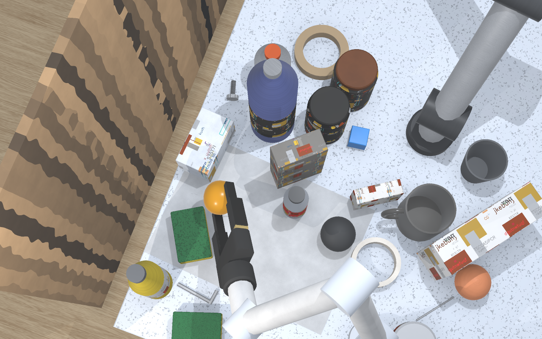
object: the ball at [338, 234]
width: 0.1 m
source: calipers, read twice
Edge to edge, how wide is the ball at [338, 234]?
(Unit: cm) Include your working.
Real span ≈ 10.0 cm (your figure)
There's nothing to calculate: the width is 10.0 cm.
